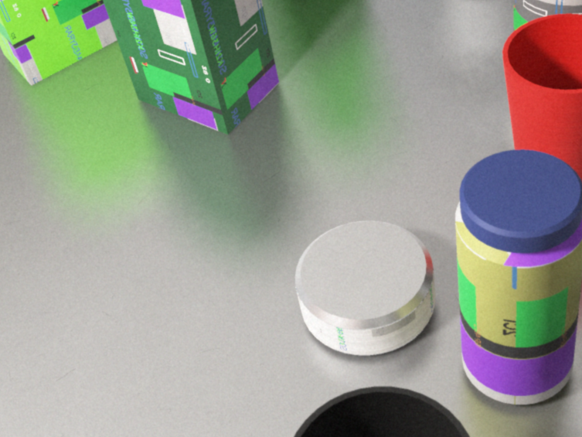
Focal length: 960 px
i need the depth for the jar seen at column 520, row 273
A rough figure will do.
45 cm
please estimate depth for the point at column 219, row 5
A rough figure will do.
68 cm
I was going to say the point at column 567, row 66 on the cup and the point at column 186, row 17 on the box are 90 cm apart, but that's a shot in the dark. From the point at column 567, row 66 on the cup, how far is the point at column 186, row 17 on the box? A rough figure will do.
26 cm
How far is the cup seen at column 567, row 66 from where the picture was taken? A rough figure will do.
62 cm
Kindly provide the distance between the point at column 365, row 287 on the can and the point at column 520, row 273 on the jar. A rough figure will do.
14 cm
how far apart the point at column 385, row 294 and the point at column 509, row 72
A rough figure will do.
15 cm
